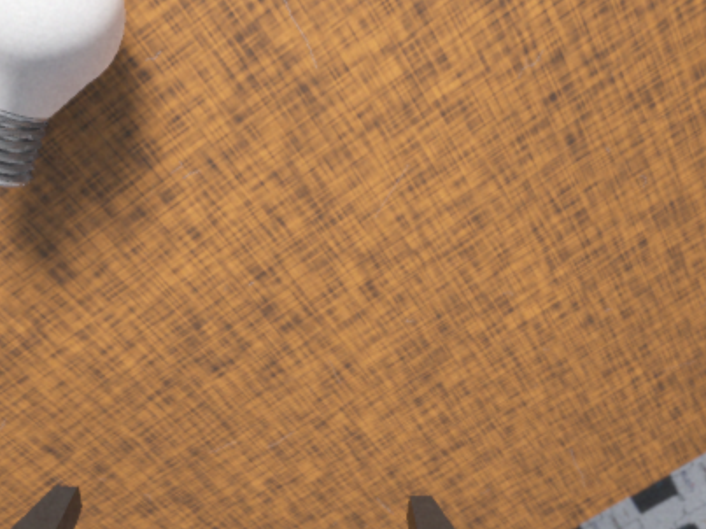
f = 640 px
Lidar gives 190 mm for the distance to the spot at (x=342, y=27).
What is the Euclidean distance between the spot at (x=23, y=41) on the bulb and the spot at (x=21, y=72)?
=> 9 mm
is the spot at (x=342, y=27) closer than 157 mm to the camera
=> No
